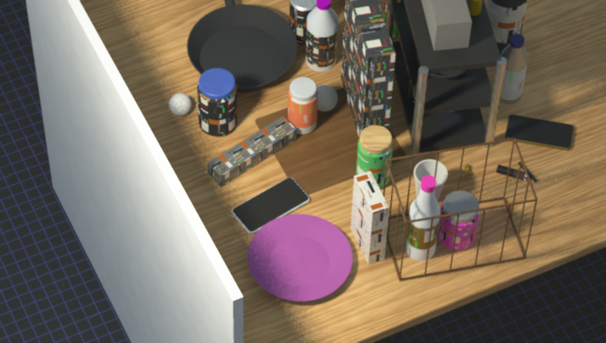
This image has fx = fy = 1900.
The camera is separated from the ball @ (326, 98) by 405 cm.
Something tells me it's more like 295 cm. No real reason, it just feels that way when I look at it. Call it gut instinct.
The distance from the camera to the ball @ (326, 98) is 405 cm.
